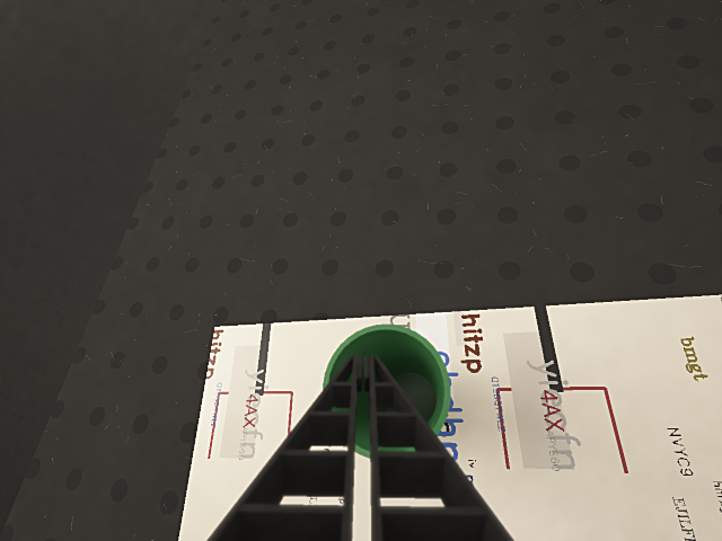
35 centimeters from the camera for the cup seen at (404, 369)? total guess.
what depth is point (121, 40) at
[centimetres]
216.6 cm
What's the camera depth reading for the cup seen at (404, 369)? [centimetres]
27.4 cm
